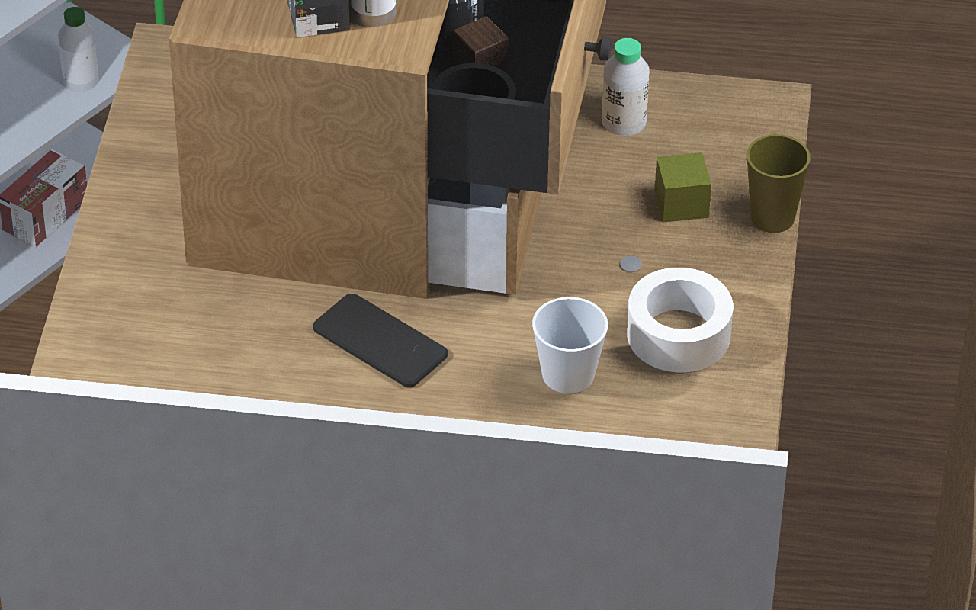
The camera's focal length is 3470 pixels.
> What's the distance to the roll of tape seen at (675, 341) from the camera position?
about 3.75 meters
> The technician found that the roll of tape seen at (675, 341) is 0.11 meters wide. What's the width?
0.11 meters
